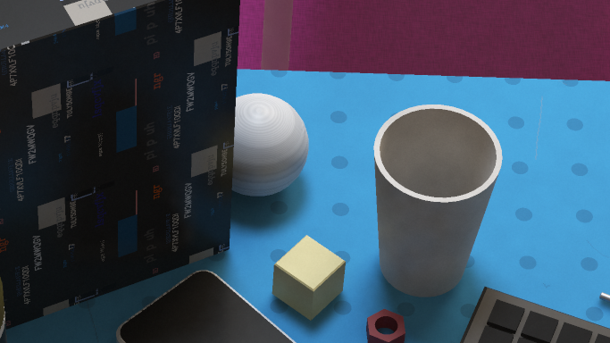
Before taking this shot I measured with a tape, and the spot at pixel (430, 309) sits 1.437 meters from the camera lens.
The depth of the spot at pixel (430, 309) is 1.437 meters.
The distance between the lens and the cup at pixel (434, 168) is 1.435 meters.
